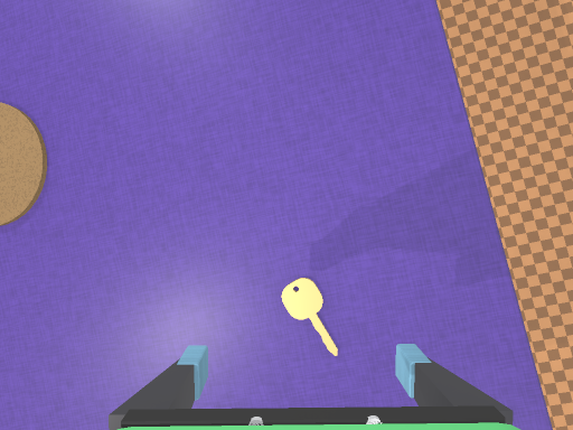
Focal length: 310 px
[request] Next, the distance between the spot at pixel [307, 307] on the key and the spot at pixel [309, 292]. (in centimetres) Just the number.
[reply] 1
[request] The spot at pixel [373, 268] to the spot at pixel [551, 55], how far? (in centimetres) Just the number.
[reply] 95.3
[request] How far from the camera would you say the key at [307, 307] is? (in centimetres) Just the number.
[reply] 21.4
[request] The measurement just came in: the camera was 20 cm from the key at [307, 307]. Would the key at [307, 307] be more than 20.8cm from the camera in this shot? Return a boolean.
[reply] false
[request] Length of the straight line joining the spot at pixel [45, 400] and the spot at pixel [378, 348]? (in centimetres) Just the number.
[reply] 24.6
